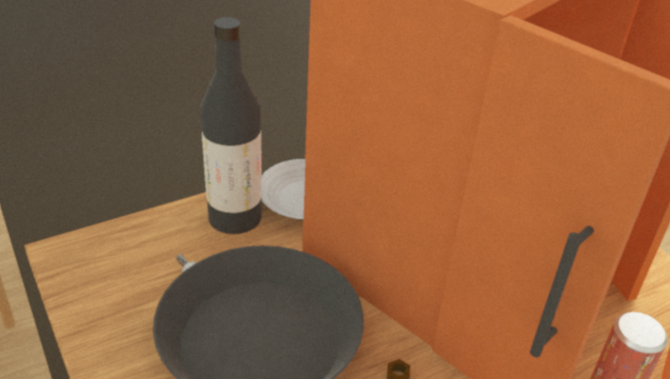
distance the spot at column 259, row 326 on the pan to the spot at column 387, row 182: 24 cm
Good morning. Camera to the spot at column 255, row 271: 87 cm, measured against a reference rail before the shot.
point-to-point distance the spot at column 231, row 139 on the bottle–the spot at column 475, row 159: 33 cm
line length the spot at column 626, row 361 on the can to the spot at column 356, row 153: 33 cm
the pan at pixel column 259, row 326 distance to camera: 82 cm
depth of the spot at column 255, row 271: 87 cm
